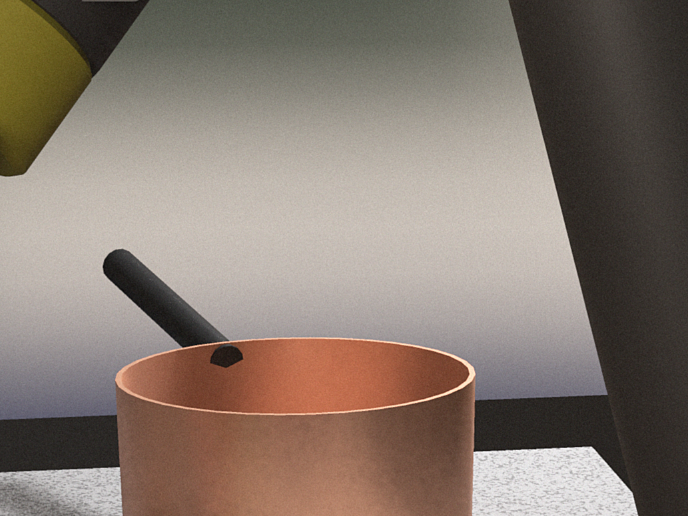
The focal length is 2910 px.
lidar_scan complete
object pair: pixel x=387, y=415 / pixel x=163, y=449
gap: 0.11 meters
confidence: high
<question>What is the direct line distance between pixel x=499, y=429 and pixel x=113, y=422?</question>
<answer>~0.692 meters.</answer>
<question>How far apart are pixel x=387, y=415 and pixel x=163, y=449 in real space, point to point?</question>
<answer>0.11 meters.</answer>
